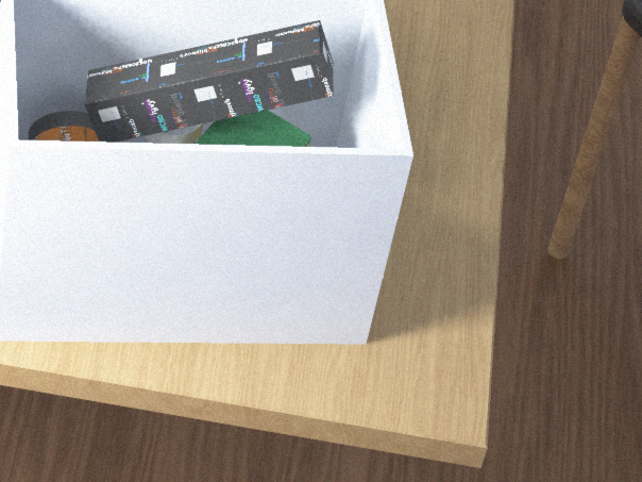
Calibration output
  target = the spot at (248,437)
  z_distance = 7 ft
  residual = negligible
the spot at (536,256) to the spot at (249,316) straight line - 3.3 ft
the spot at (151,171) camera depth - 4.2 ft
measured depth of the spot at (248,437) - 7 ft
